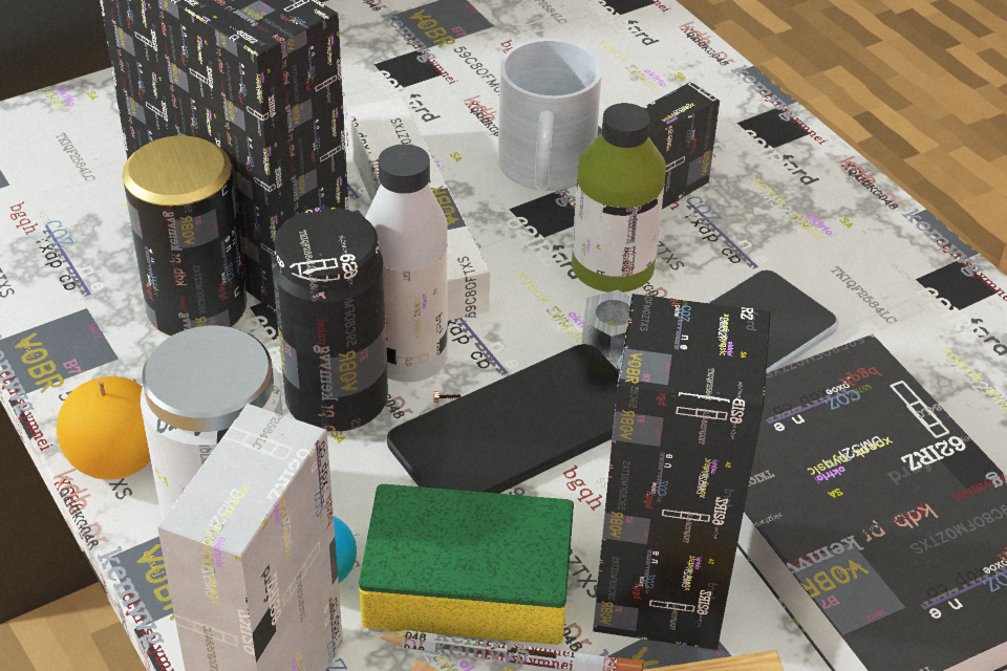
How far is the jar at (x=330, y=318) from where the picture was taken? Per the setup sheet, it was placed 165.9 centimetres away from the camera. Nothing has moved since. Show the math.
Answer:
Depth = 165.9 cm (your figure)
There's nothing to calculate: the depth is 165.9 cm.
